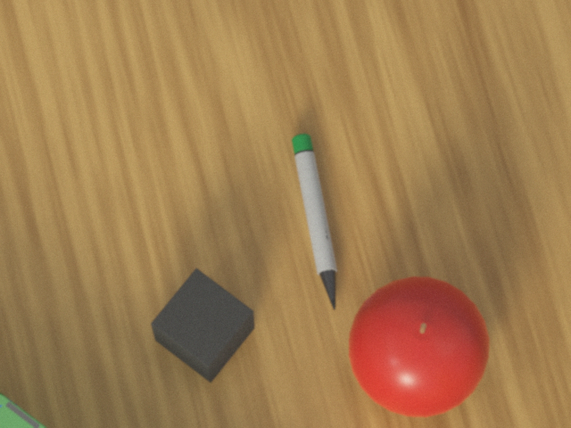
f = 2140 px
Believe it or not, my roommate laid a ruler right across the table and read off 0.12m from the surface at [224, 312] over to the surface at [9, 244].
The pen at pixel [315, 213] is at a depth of 1.04m.
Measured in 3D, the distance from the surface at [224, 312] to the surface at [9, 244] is 0.12m.
